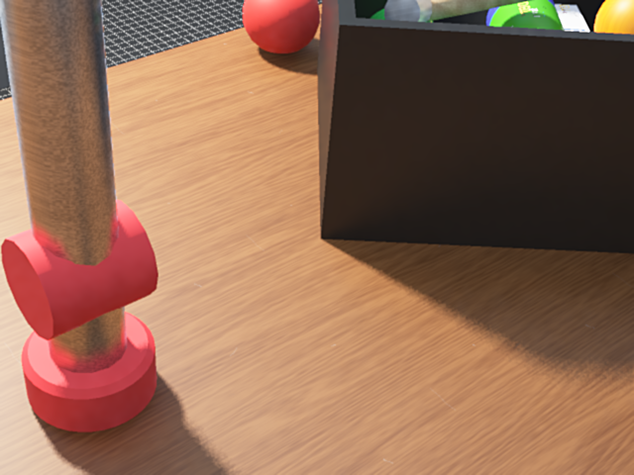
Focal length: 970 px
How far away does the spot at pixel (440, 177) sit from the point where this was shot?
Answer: about 676 millimetres
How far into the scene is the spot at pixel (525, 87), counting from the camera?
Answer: about 632 millimetres
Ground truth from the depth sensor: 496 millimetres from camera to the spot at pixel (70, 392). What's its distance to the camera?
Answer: 496 millimetres
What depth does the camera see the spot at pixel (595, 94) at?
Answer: about 593 millimetres
